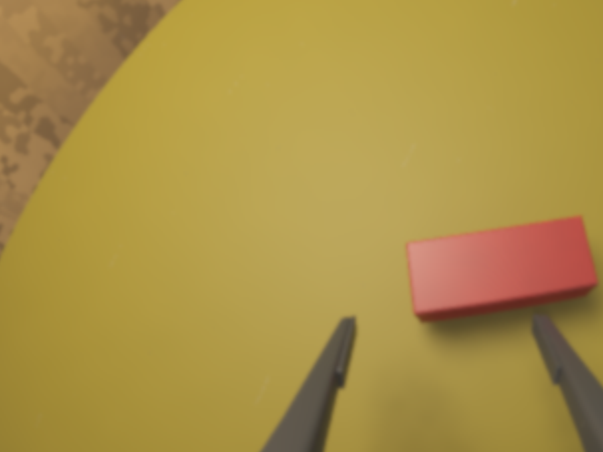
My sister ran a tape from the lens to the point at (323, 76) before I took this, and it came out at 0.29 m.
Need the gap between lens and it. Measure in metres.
The stated value is 0.29 m.

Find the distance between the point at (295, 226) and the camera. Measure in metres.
Depth: 0.252 m.

